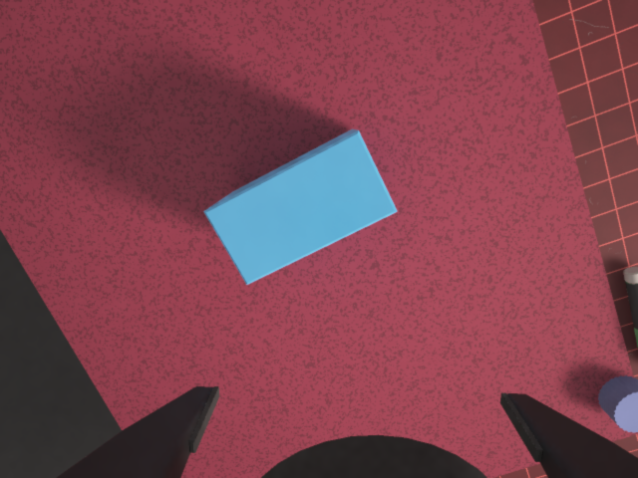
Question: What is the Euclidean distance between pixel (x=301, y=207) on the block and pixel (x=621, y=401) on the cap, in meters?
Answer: 0.296

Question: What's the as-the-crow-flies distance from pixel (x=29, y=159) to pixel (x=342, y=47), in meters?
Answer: 0.244

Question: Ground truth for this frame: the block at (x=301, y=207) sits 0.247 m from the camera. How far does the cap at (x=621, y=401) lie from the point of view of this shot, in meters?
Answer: 0.337

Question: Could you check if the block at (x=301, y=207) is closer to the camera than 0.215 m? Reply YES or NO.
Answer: NO

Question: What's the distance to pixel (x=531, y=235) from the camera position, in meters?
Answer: 0.328

